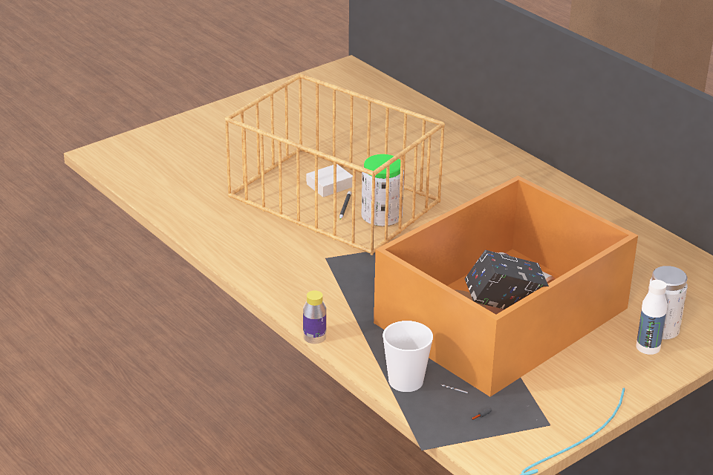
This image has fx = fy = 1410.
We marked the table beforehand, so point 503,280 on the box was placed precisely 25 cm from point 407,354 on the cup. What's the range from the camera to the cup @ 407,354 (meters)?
About 2.9 m.
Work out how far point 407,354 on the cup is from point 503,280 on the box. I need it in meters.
0.25 m.
